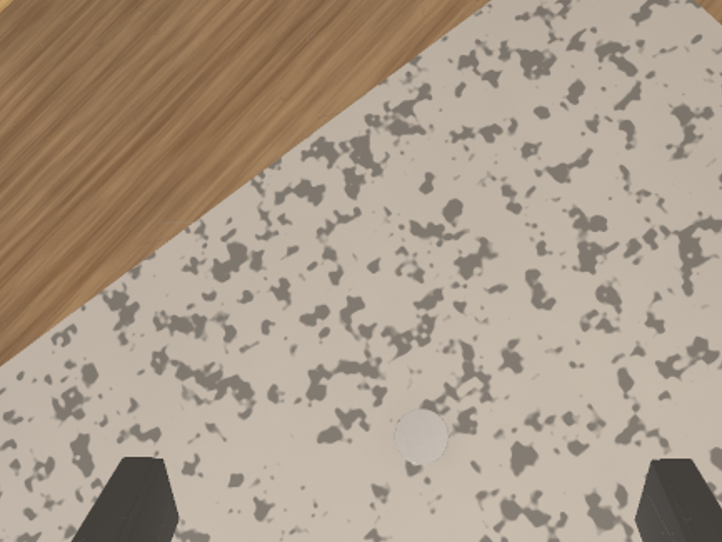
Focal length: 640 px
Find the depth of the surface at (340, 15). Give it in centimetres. About 28.3 cm.
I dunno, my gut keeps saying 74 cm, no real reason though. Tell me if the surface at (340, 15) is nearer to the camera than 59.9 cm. Yes.
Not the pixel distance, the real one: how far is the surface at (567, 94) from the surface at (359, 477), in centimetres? About 16.9 cm.
